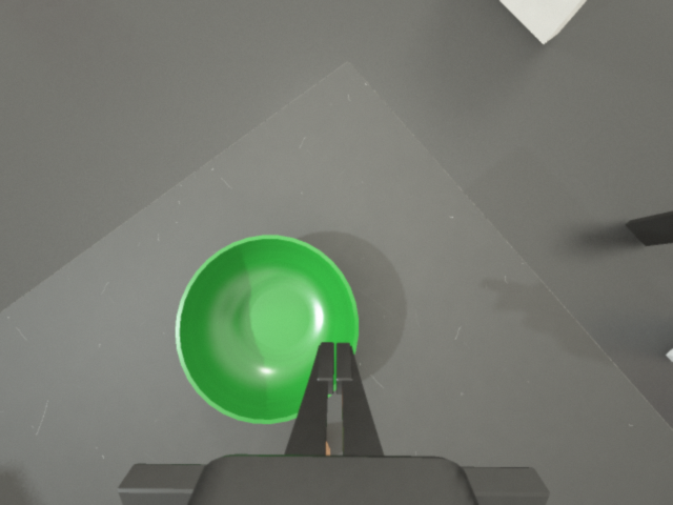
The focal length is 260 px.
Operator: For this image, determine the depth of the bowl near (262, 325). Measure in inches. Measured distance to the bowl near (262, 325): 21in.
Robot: Relative to the camera, the bowl near (262, 325) sits at a depth of 21in.
